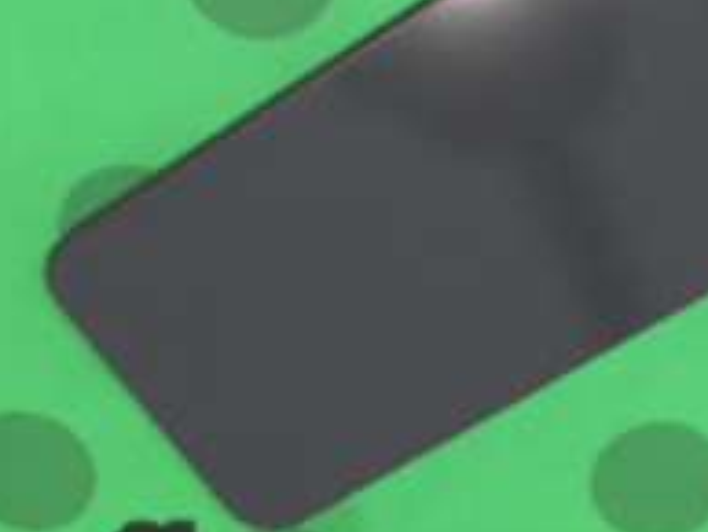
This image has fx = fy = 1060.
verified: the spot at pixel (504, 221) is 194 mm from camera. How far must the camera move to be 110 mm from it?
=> 84 mm
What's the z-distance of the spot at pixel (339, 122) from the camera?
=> 190 mm
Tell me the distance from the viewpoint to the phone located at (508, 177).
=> 191 mm
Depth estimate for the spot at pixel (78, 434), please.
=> 229 mm
